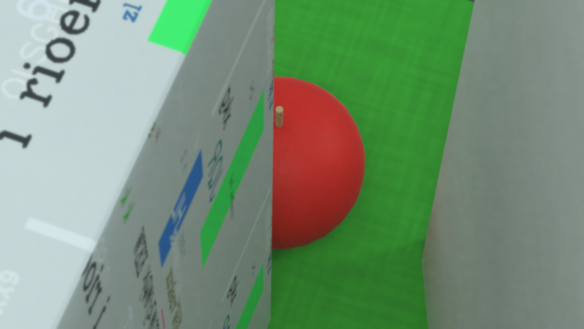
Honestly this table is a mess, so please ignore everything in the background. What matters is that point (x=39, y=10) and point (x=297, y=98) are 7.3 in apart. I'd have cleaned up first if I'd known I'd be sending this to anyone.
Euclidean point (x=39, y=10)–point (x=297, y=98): 7.3 in
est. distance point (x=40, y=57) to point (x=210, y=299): 4.3 in
